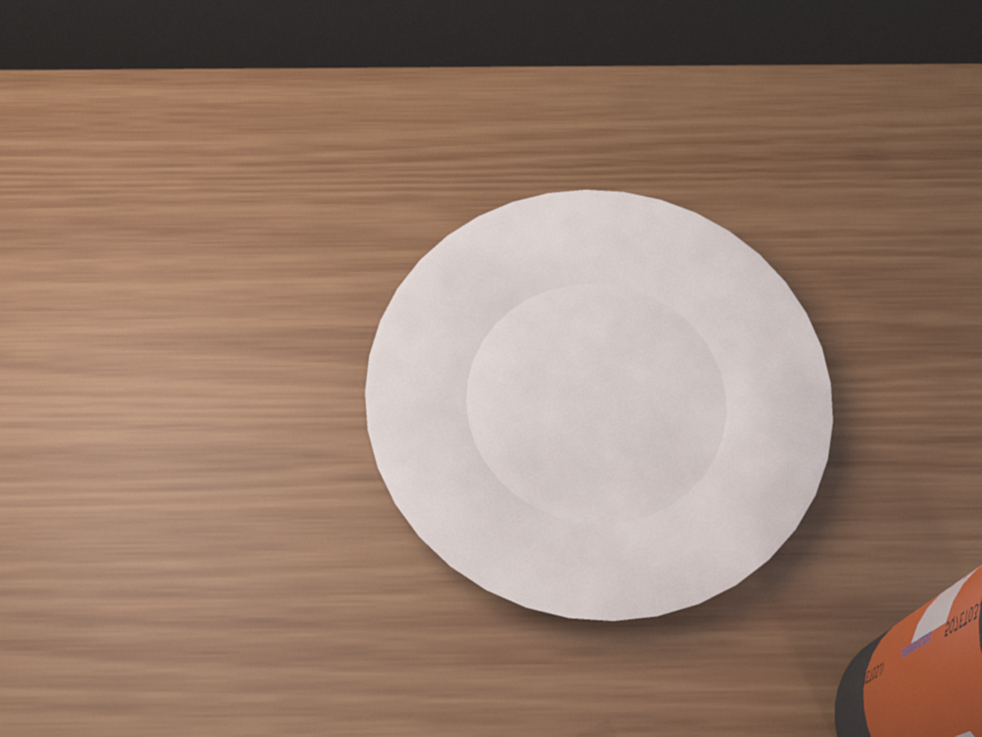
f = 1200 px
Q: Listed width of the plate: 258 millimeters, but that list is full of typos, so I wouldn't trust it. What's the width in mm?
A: Roughly 196 millimeters.
